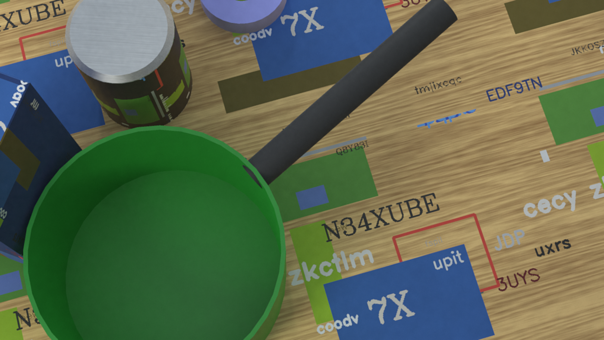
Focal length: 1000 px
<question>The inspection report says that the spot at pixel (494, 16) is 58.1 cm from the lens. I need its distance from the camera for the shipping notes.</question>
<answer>58.1 cm</answer>
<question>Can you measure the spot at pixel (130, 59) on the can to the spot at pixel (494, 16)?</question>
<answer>roughly 21.8 cm</answer>
